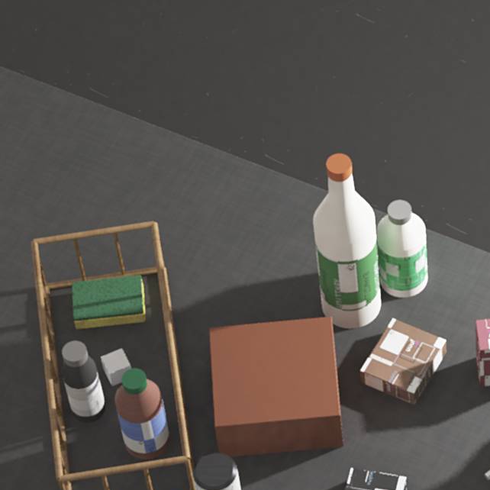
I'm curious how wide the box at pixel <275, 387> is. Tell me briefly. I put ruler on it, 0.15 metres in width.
The physical width of the box at pixel <275, 387> comes out to 0.15 metres.
